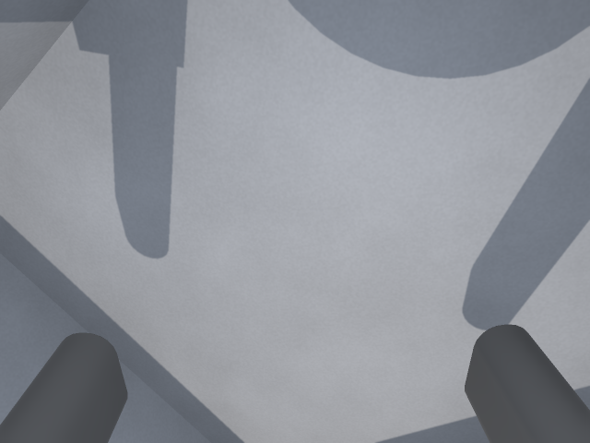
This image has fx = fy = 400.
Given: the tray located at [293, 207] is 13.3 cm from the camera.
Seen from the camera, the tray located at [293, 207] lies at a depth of 13.3 cm.
